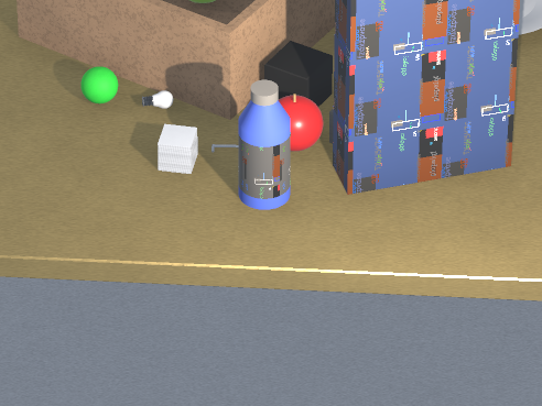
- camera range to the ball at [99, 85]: 3.75 m.
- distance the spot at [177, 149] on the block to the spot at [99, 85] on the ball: 0.15 m.
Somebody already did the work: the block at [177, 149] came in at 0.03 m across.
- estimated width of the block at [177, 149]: 0.03 m.
